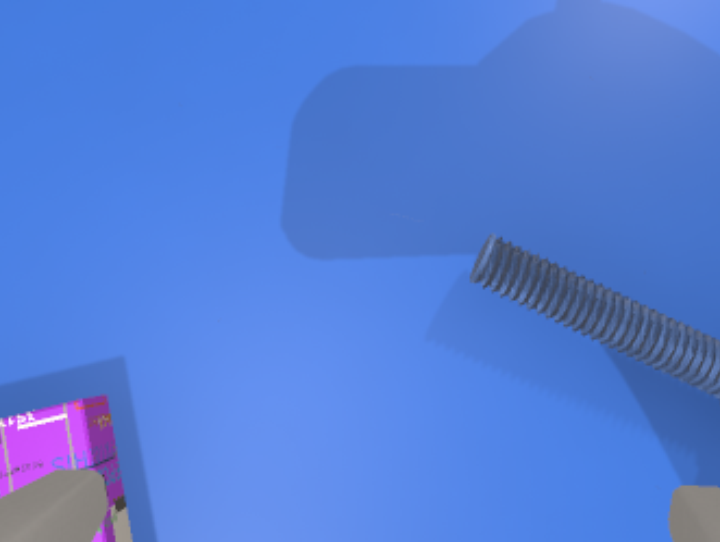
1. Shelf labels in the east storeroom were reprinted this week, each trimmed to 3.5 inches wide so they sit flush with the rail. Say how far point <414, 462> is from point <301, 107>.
5.4 inches
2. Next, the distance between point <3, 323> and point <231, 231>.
3.2 inches
